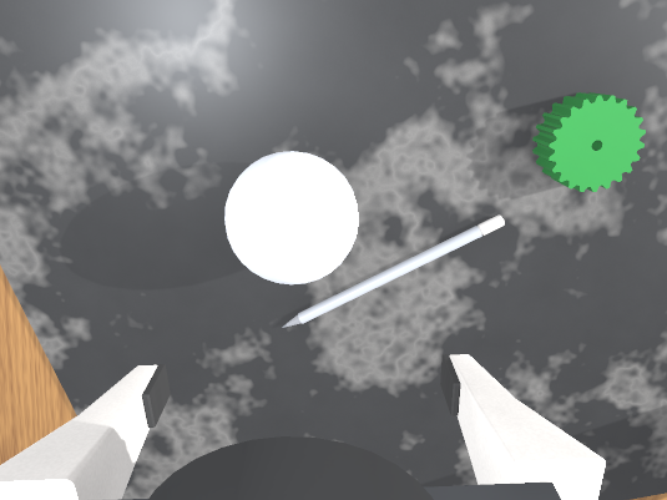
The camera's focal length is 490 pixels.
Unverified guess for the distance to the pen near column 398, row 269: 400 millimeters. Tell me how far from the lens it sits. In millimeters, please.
Estimated at 288 millimeters.
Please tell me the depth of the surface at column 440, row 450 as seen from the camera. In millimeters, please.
Looks like 346 millimeters.
